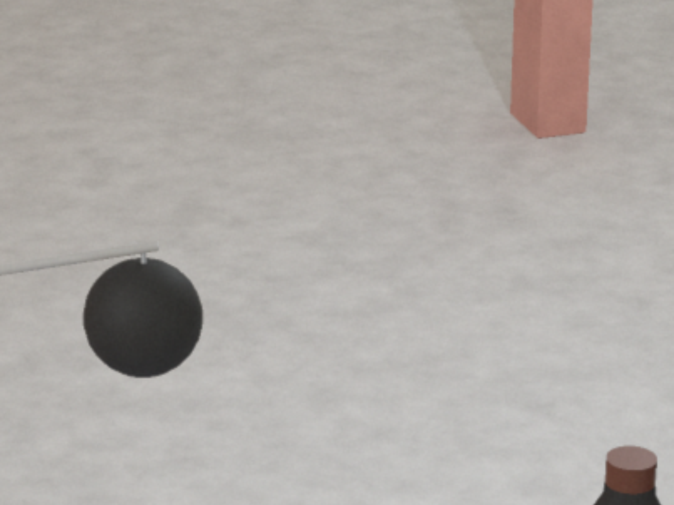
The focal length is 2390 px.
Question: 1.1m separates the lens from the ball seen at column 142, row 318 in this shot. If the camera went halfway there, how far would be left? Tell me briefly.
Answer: Going by the figure you gave, it's 0.55m.

